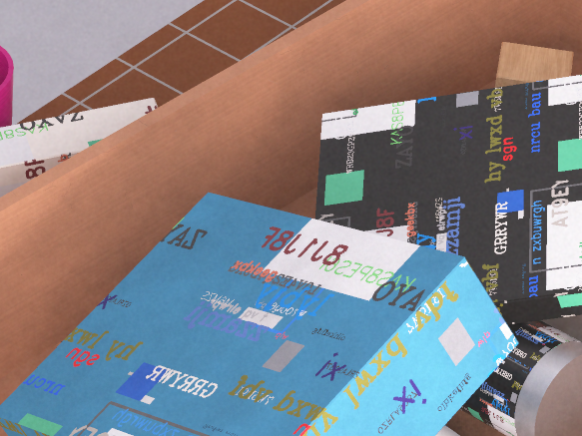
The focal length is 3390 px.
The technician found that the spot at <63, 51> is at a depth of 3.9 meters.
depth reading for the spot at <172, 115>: 2.4 meters
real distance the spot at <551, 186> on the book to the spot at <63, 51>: 1.7 meters
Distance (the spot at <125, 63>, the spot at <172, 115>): 0.3 meters
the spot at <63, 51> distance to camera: 3.9 meters
